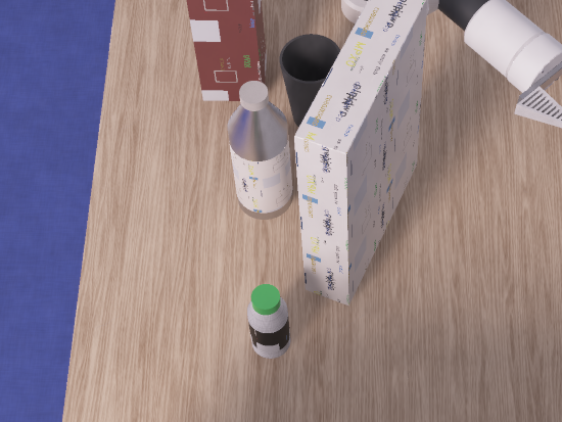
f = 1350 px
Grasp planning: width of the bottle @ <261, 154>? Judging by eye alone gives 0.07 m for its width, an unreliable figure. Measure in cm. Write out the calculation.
Depth ≈ 146.4 cm
Edges: (230, 152), (288, 147)
Size in pixels = √((288 − 230)² + (152 − 147)²) = 58 px
Physical size = depth × size in pixels / focal length = 146.4 × 58 / 1350 = 6.3 cm
